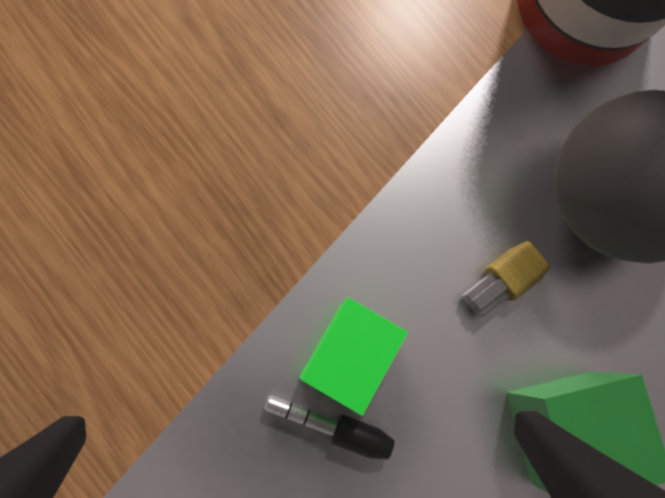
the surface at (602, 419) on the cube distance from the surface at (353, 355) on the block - 0.091 m
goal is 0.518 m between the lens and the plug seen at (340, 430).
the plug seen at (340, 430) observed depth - 0.238 m
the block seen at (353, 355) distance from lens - 0.23 m
